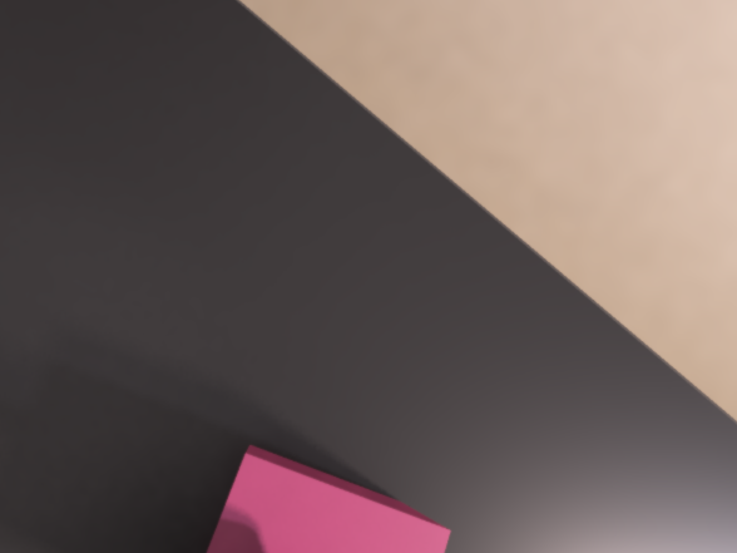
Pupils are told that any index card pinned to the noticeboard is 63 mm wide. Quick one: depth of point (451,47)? 442 mm
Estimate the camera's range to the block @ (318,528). 122 mm
